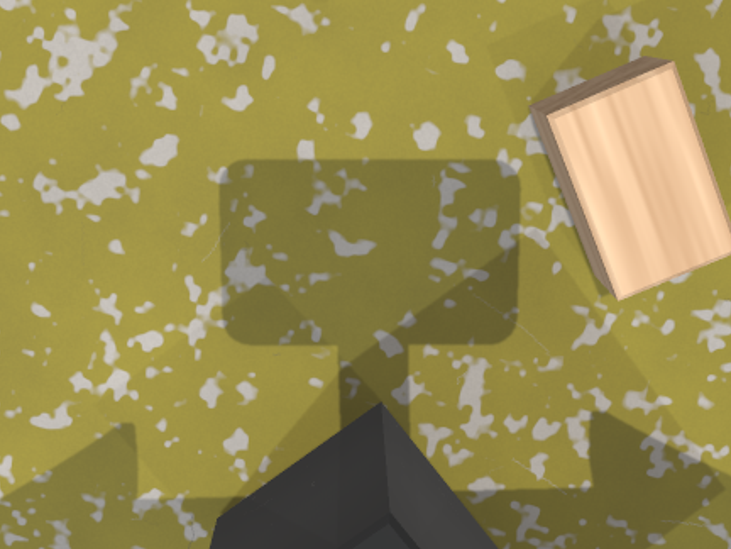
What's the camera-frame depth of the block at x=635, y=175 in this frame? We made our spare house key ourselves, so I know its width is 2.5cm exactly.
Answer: Approximately 25cm.
